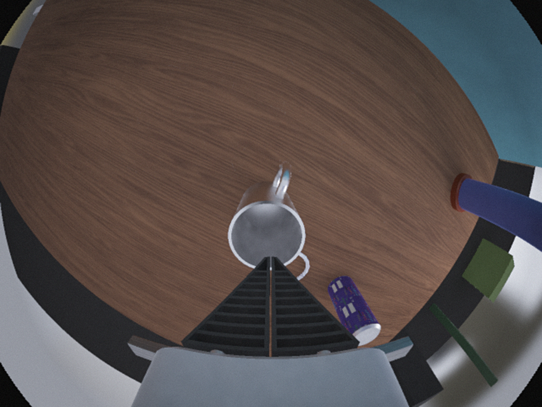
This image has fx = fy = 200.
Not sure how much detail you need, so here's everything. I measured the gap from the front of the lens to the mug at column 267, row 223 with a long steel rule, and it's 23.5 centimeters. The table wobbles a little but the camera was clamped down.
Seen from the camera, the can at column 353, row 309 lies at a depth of 19.6 centimeters.
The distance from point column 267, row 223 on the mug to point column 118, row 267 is 27.5 centimeters.
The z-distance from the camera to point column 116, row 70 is 17.1 centimeters.
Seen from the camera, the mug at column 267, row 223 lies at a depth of 23.5 centimeters.
